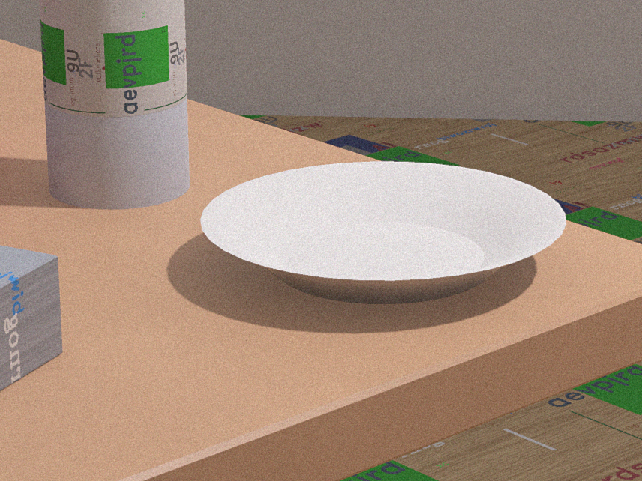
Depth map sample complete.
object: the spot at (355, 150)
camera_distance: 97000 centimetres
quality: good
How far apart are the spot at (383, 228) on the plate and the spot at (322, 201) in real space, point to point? Somewhere around 2.9 centimetres.
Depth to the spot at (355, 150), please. That 97000 centimetres doesn't fit this picture. I'd estimate 359.8 centimetres.
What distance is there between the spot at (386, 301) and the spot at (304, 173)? Estimated: 10.8 centimetres.
